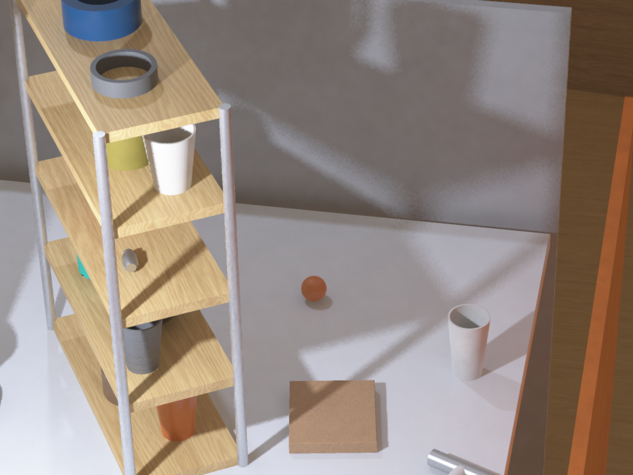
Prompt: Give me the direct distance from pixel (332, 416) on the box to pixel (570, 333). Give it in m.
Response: 1.75

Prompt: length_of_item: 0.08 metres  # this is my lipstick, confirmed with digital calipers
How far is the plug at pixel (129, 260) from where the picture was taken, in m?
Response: 2.97

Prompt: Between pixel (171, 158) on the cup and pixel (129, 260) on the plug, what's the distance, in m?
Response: 0.21

